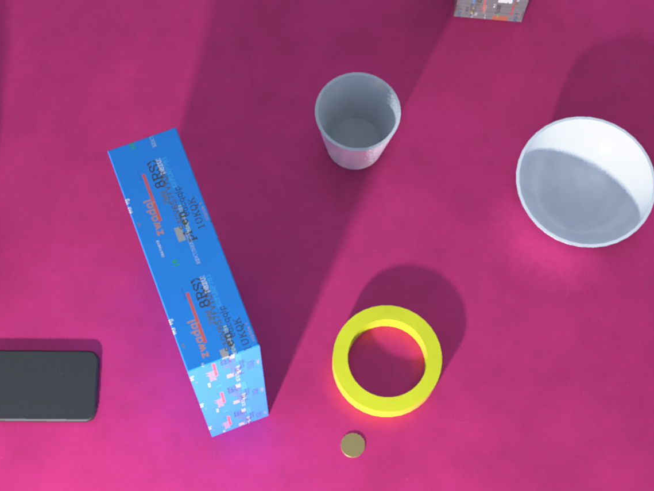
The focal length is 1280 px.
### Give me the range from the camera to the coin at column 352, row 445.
Roughly 121 centimetres.

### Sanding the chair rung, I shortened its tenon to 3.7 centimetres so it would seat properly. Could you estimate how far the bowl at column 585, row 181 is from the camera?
130 centimetres.

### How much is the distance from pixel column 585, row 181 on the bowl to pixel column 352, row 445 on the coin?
I'd say 36 centimetres.

